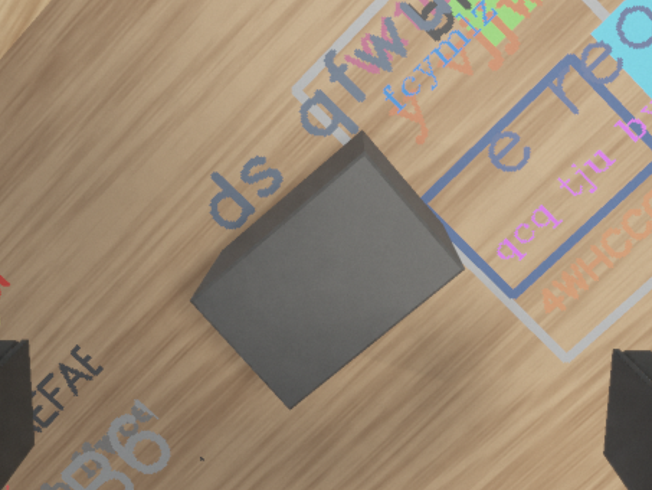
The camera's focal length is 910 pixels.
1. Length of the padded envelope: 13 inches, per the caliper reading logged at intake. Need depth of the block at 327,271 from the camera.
9.1 inches
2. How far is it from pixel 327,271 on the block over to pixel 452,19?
3.8 inches
